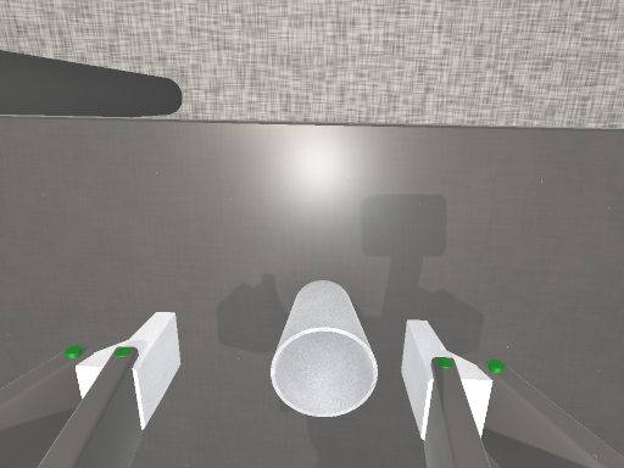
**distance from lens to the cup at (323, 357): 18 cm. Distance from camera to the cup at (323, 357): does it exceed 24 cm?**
nope

